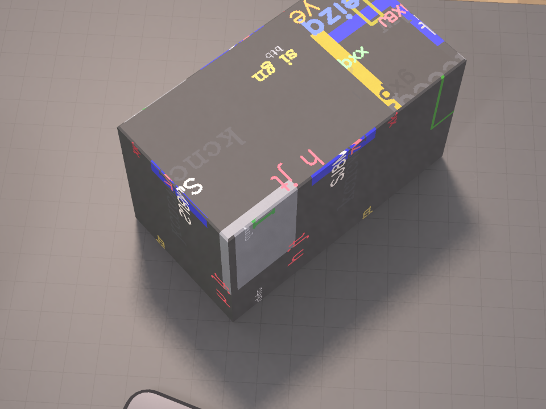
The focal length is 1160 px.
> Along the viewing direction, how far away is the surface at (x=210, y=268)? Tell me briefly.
The depth of the surface at (x=210, y=268) is 46.4 cm.
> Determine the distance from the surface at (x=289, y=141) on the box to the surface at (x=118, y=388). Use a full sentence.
The straight-line distance between the surface at (x=289, y=141) on the box and the surface at (x=118, y=388) is 12.5 cm.
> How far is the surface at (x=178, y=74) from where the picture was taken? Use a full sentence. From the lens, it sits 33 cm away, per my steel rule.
Seen from the camera, the surface at (x=178, y=74) lies at a depth of 33 cm.
